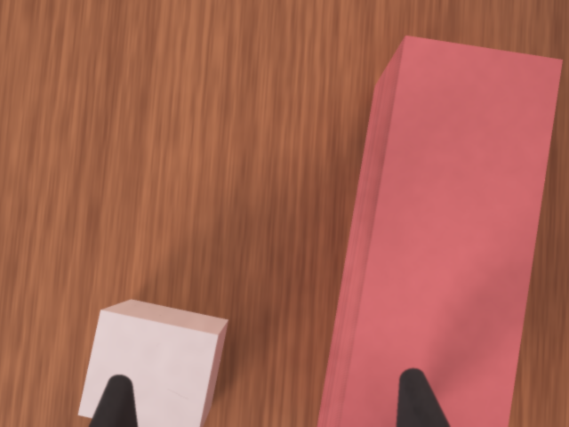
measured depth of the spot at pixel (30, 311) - 17 centimetres
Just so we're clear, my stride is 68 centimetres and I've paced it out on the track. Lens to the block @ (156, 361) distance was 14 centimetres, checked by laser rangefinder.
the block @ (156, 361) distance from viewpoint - 14 centimetres
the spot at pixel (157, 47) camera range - 18 centimetres
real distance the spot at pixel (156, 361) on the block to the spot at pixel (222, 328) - 2 centimetres
